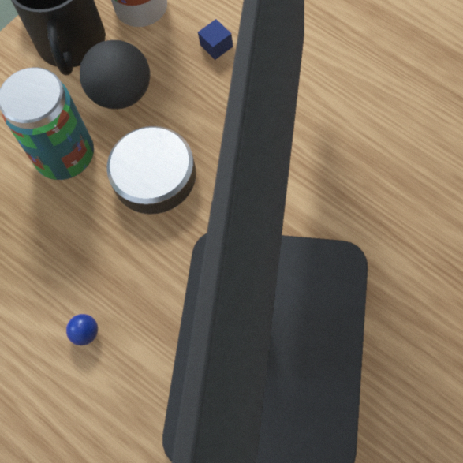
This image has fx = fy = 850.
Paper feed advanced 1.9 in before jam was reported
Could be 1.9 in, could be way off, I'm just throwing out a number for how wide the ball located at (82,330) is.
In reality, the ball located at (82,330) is 1.1 in wide.
